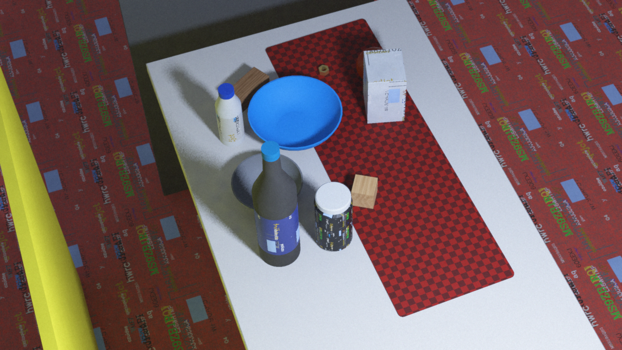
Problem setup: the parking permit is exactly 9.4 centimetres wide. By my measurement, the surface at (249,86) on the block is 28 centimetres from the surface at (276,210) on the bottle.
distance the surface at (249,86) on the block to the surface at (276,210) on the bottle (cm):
28
